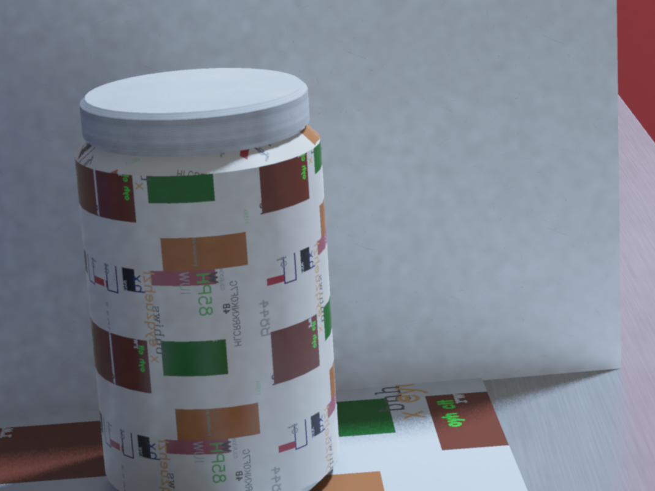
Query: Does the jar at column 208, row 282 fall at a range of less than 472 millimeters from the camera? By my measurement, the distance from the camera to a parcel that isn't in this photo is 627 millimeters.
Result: no
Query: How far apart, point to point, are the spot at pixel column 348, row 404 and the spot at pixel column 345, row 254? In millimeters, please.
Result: Estimated: 60 millimeters.
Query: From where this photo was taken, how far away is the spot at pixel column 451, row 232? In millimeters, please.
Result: Its depth is about 740 millimeters.
